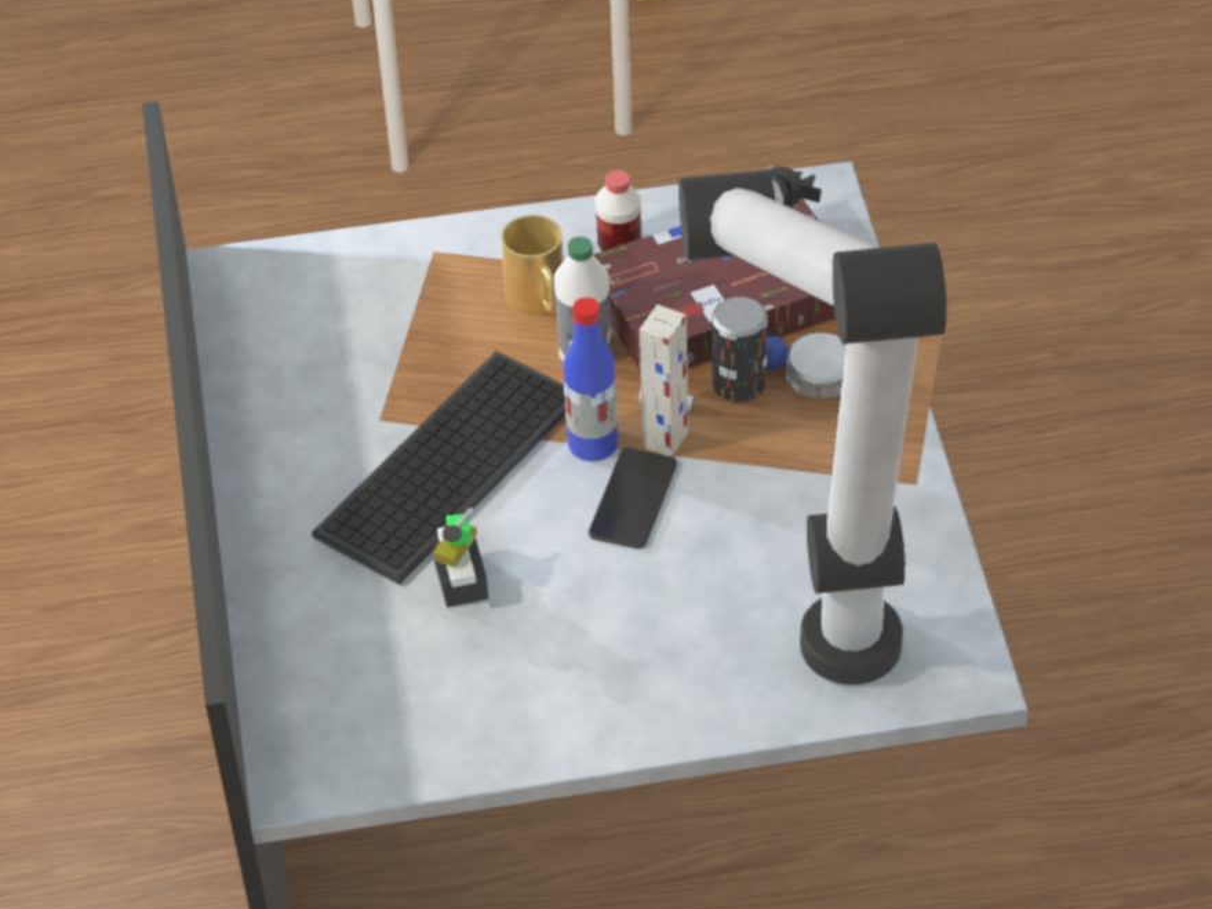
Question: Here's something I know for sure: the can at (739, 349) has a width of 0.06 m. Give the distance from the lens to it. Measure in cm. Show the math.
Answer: Actual size ~ 6.0 cm (as stated)
Endpoints: (712, 349), (765, 349)
Apparent size = 765 - 712 = 53 px
Focal length ~ 3080 px
Depth = focal length * actual size / apparent size = 3080 * 6.0 / 53 = 348.7 cm
